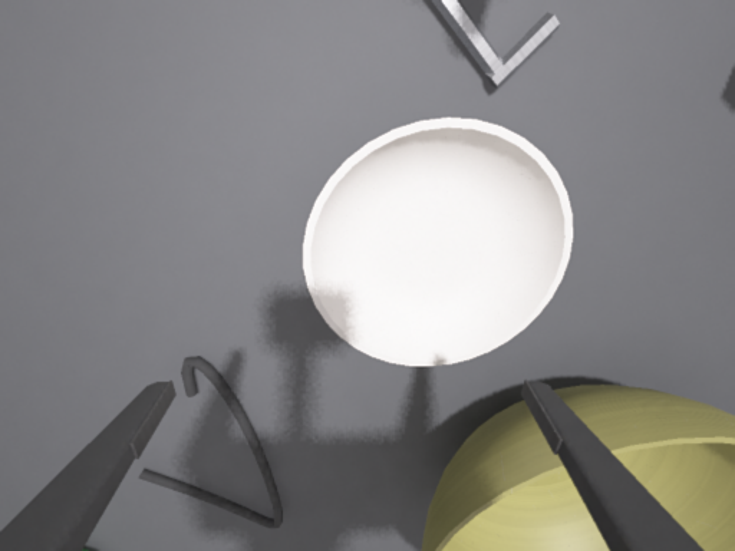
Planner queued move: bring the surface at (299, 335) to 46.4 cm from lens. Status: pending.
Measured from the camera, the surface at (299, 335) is 19.7 cm away.
